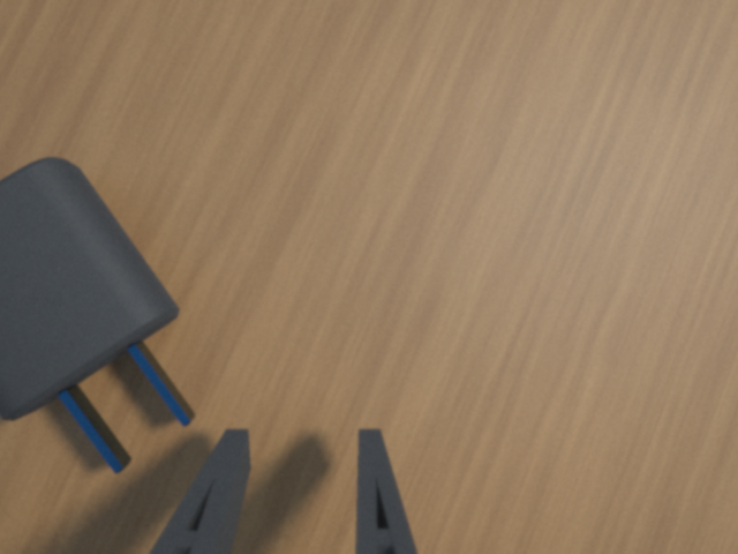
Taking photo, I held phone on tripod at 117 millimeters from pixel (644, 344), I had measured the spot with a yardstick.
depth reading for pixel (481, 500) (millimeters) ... 113
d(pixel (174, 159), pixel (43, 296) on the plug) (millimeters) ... 30
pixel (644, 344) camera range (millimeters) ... 117
